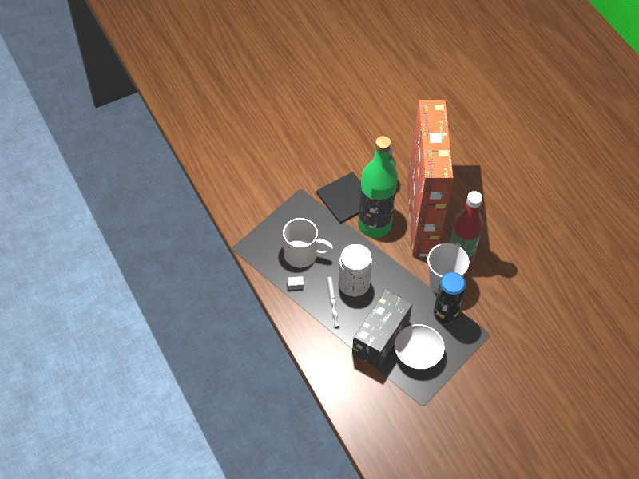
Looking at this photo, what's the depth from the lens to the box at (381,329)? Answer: approximately 2.18 m
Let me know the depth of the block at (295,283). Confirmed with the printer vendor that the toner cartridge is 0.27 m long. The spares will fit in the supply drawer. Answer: approximately 2.3 m
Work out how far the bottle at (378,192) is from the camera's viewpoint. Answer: approximately 2.24 m
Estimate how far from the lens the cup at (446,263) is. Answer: approximately 2.32 m
